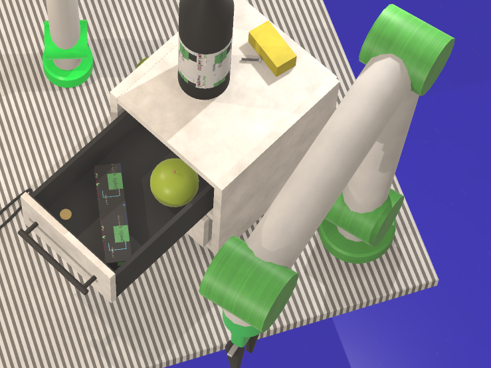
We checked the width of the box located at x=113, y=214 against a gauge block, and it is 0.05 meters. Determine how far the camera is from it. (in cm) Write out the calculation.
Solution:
Actual size = 5.0 cm (given)
Edges: (99, 218), (126, 215)
Size in pixels = √((126 − 99)² + (218 − 215)²) = 27 px
Focal length ≈ 2120 px
Distance = focal length × actual size / size in pixels = 2120 × 5.0 / 27 = 392.6 cm
